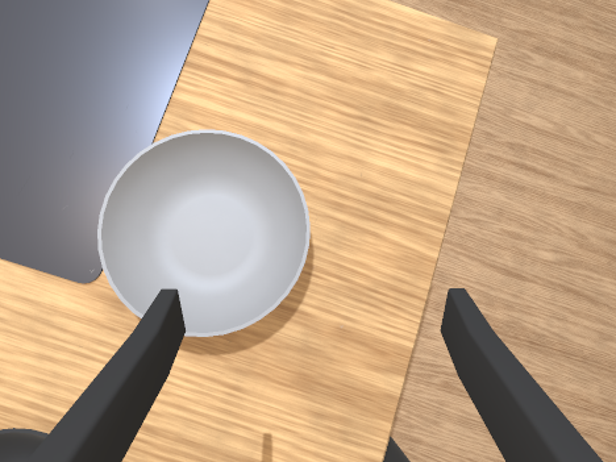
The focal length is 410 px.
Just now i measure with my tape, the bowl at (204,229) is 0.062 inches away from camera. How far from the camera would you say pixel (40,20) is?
15.1 inches or so.

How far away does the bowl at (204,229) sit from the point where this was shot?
I think there's been a mix-up: it looks like 14.3 inches, not 0.062 inches.

